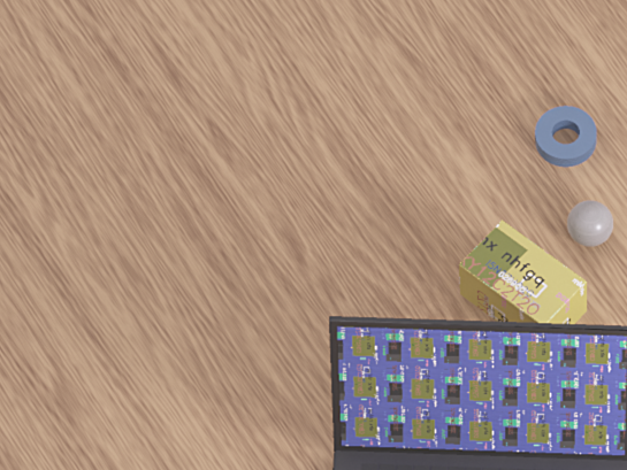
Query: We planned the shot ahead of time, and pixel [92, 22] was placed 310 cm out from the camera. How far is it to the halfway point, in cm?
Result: 155 cm
